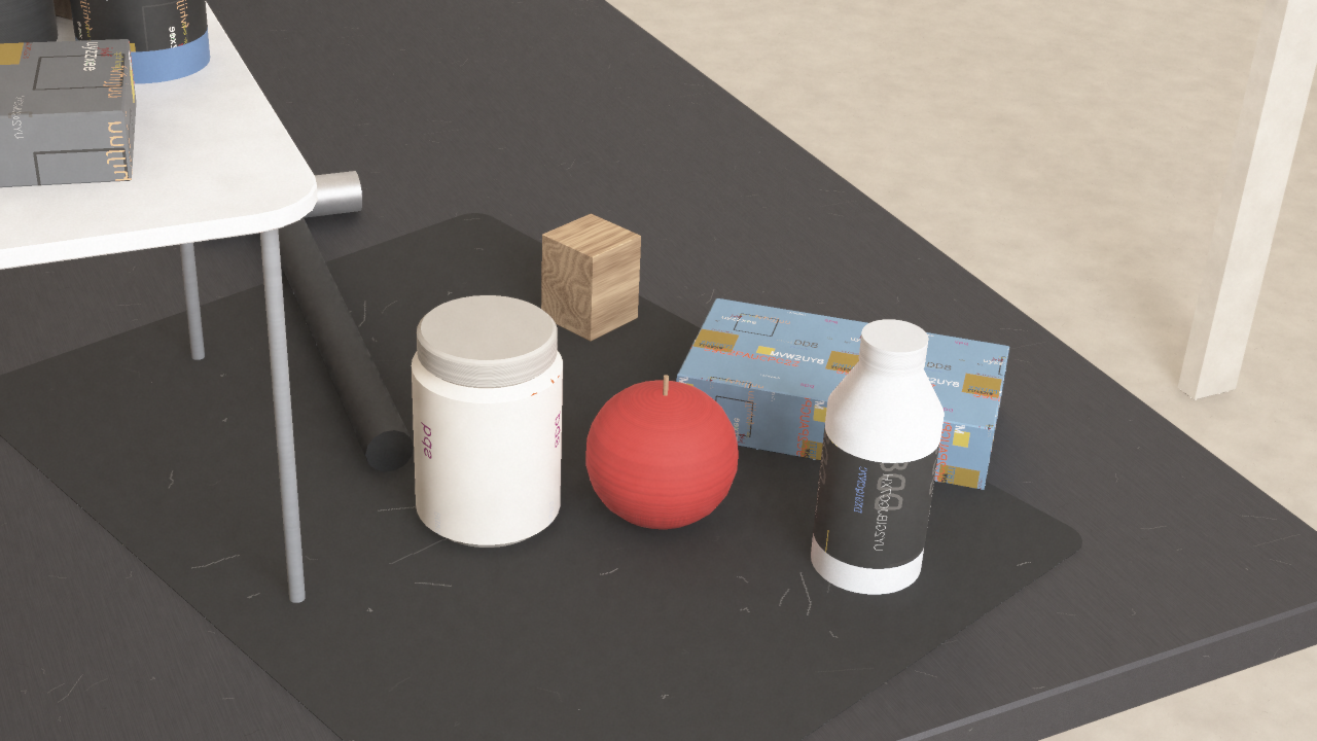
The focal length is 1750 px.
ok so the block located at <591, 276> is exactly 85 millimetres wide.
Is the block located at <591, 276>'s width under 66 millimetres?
no
